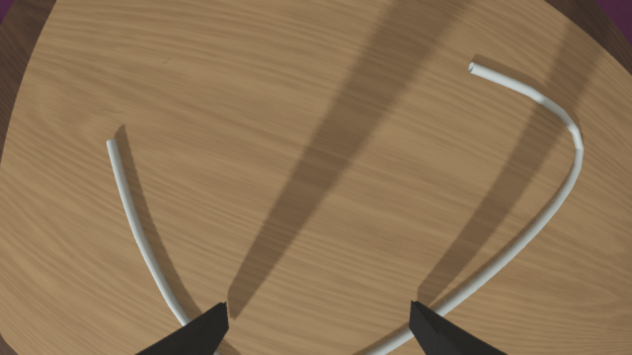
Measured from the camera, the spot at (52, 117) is 0.132m away.
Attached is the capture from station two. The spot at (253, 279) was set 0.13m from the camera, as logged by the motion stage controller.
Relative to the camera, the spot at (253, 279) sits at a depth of 0.13m.
